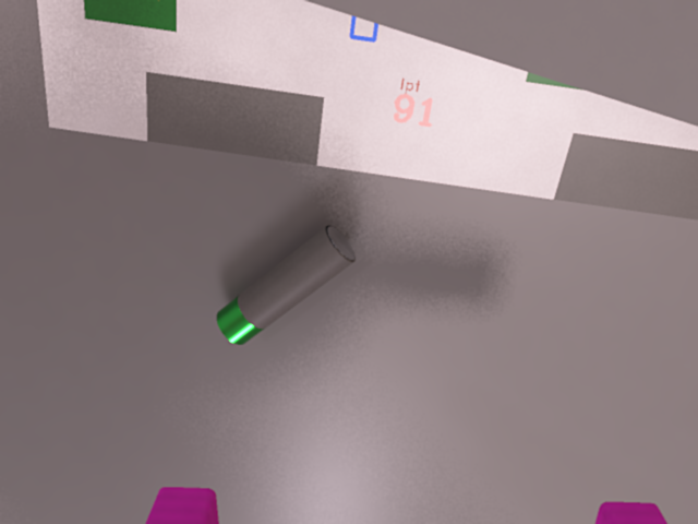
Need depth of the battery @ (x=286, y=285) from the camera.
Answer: About 18.2 centimeters
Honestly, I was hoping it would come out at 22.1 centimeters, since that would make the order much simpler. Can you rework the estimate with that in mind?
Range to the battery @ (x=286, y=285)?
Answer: About 18.2 centimeters
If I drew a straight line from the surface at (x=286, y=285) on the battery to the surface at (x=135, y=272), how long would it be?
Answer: About 5.7 centimeters
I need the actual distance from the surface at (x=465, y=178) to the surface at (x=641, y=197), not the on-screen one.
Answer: About 5.4 centimeters
